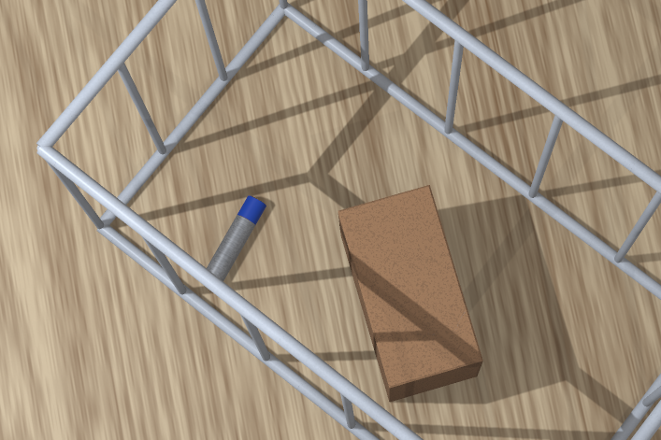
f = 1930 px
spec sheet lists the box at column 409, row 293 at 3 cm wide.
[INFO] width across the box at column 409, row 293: 3 cm
